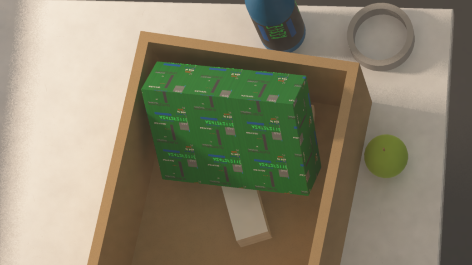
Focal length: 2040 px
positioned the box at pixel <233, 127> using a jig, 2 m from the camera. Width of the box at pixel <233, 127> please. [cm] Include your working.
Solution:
Distance from the camera ≈ 200.0 cm, as given
Opposite edges: (148, 120), (315, 136)
Size in pixels = √((315 − 148)² + (136 − 120)²) = 168 px
Physical size = distance from the camera × size in pixels / focal length = 200.0 × 168 / 2040 = 16.5 cm
